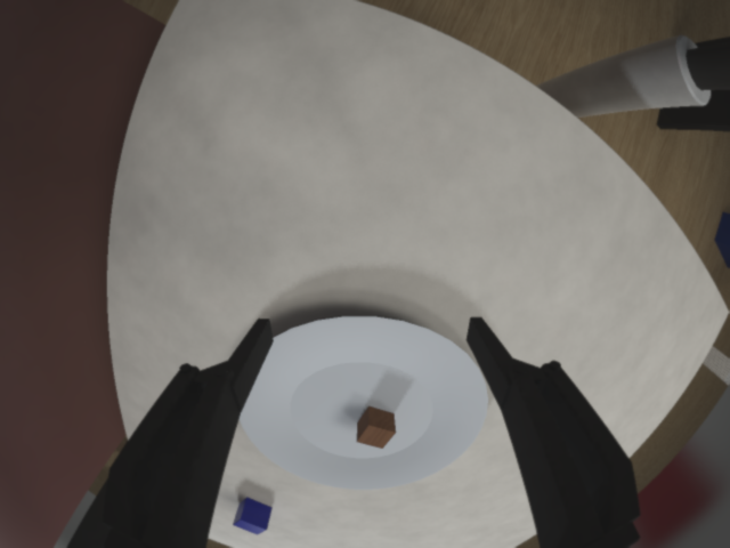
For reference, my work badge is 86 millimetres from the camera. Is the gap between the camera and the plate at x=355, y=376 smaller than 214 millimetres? nope
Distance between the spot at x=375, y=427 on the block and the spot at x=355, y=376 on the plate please 54 millimetres
